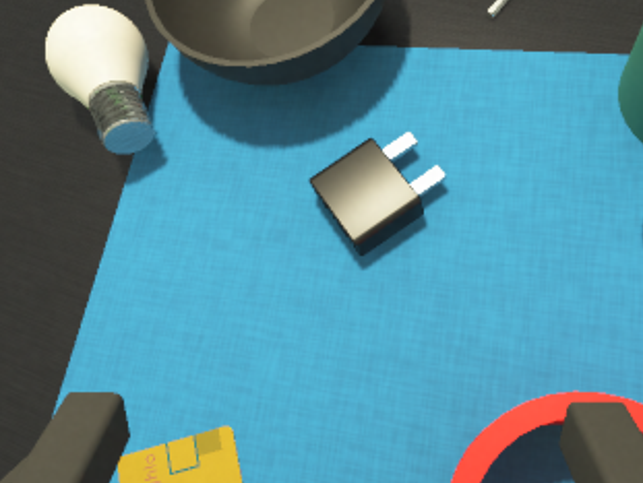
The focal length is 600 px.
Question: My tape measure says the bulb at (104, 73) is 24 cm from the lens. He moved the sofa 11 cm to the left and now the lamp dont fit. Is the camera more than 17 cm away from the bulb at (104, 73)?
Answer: Yes.

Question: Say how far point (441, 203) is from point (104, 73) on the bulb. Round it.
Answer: Roughly 14 cm.

